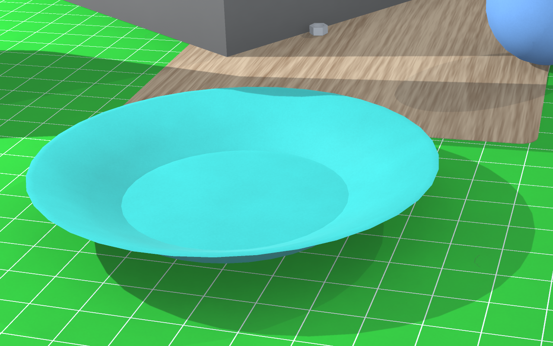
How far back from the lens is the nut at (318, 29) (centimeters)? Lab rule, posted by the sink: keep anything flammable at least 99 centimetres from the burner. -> 66.3
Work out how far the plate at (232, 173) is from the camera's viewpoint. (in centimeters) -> 48
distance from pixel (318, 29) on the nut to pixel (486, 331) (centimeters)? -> 32.9
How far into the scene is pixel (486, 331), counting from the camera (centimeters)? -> 36.8
